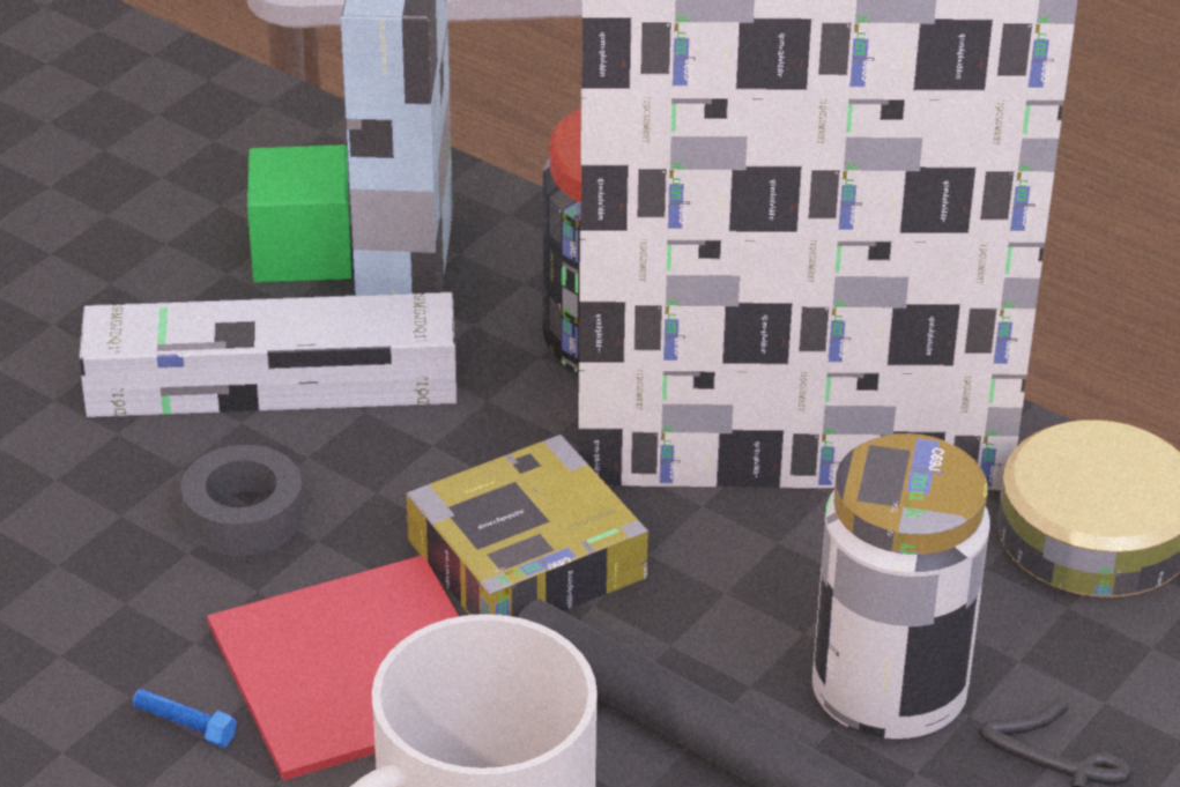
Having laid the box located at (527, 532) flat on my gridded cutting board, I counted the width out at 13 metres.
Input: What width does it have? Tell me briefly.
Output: It looks closer to 0.09 metres, so I'd double-check that 13 metres.
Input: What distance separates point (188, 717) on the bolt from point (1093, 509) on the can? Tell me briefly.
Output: Roughly 0.4 metres in a straight line.
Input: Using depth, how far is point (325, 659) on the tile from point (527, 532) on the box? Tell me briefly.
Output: Close to 0.1 metres.
